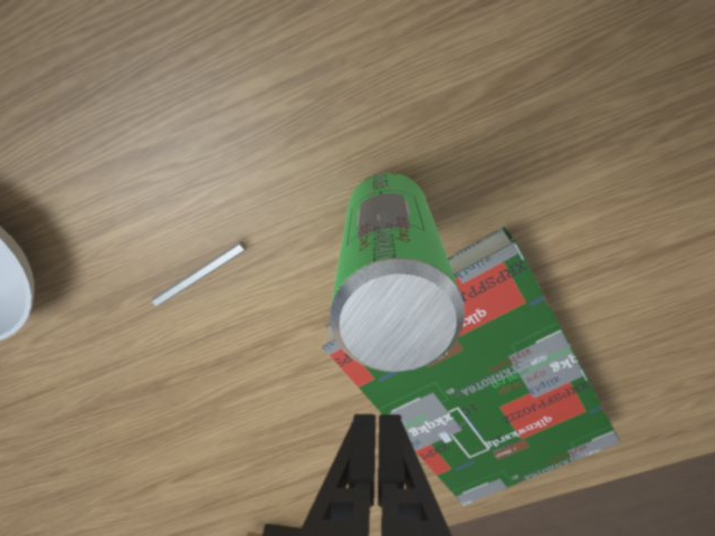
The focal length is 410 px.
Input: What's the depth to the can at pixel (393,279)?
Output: It's about 5.8 inches away.
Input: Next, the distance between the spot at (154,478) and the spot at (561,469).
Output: My estimate is 15.6 inches.
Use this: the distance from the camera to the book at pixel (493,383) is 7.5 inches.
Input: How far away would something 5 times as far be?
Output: That comes to 37.5 inches.
